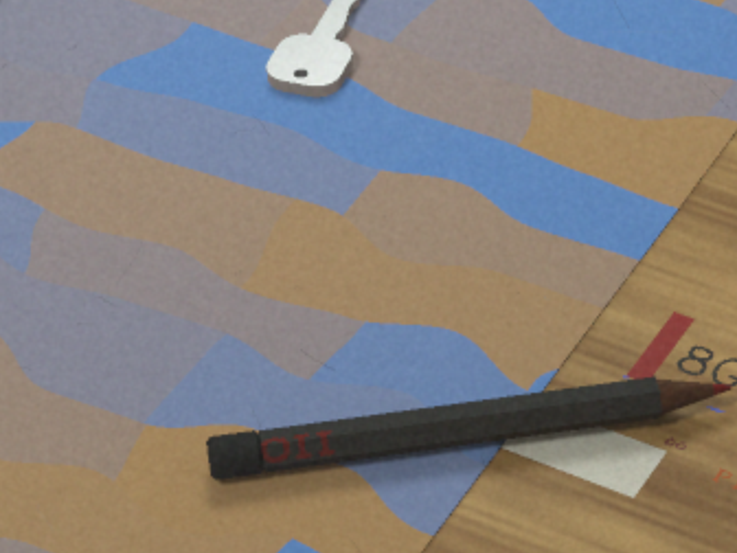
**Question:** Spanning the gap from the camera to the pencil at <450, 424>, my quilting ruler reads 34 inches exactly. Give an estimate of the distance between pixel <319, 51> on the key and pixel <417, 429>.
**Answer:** About 6.9 inches.

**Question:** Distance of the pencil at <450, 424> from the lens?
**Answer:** 34 inches.

